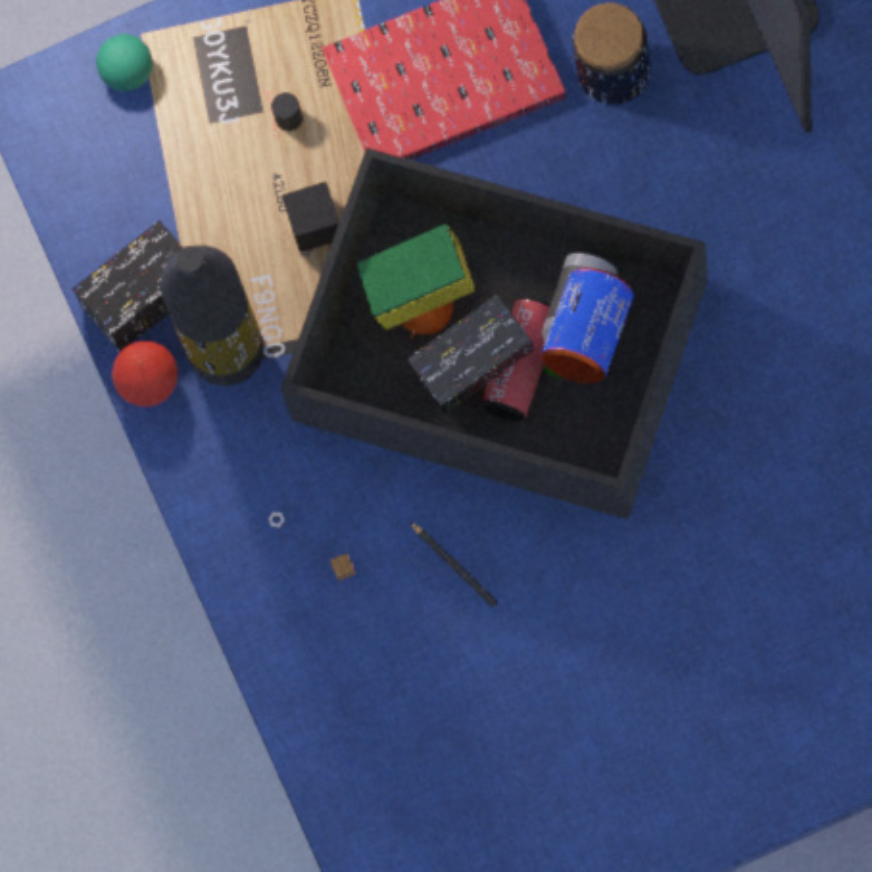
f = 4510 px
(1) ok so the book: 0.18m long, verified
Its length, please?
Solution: 0.18m
